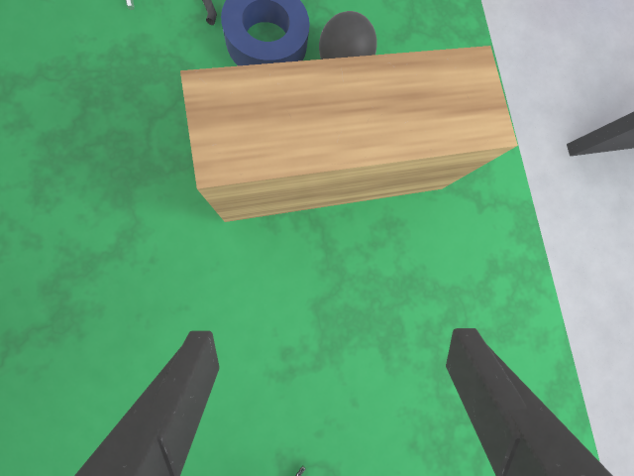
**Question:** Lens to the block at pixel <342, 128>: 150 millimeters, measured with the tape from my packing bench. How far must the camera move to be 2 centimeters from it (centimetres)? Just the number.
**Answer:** 13

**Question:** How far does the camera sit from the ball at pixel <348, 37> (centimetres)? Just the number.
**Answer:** 20

